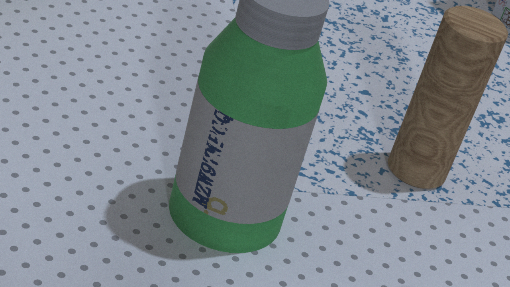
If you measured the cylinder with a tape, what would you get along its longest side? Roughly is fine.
8 centimetres

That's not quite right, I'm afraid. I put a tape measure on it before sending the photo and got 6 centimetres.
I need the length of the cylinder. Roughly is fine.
6 centimetres

